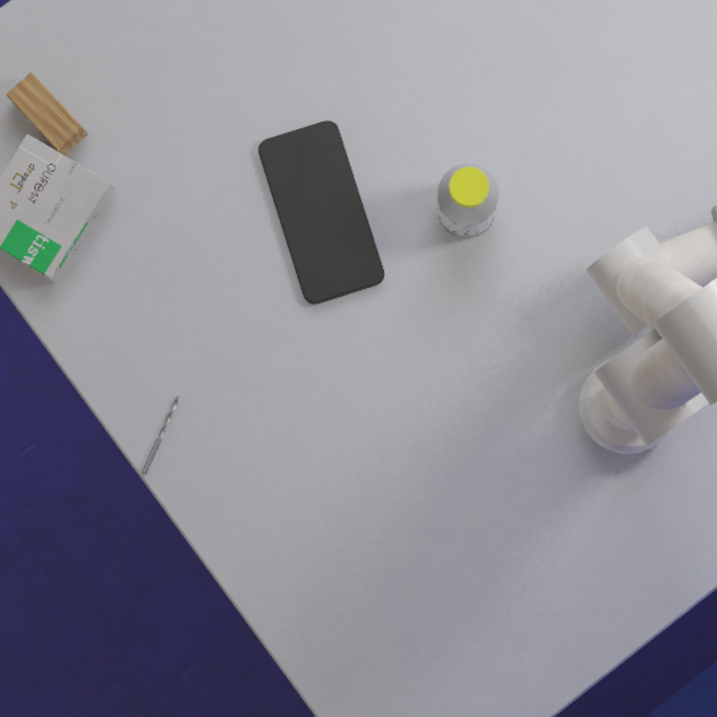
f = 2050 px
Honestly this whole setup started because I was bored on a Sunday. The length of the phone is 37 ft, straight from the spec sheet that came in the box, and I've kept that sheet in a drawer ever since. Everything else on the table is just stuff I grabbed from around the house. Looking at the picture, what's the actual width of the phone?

0.2 ft

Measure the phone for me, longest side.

It looks closer to 0.5 ft, so I'd double-check that 37 ft.

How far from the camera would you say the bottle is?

5.1 ft

